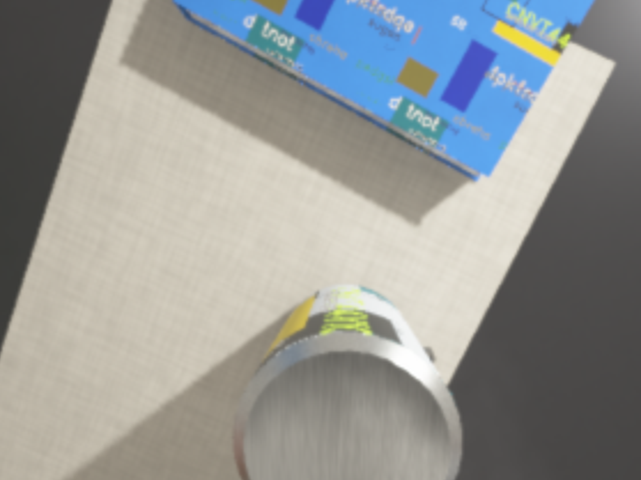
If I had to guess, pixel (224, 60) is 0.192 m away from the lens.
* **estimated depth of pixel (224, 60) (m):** 0.252
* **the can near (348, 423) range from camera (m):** 0.129
